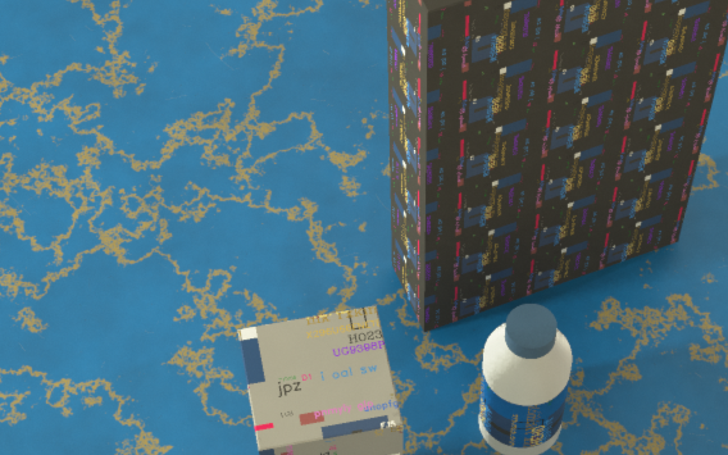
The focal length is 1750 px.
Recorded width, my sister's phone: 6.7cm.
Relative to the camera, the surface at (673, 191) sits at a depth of 112.4cm.
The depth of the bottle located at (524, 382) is 102.4cm.
